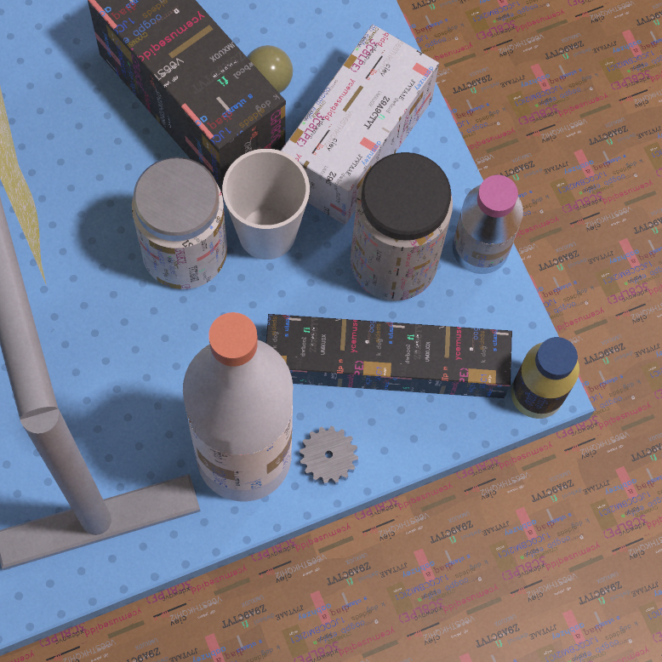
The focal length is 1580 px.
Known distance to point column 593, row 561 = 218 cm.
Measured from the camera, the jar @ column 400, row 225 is 117 cm away.
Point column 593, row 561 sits 218 cm from the camera.
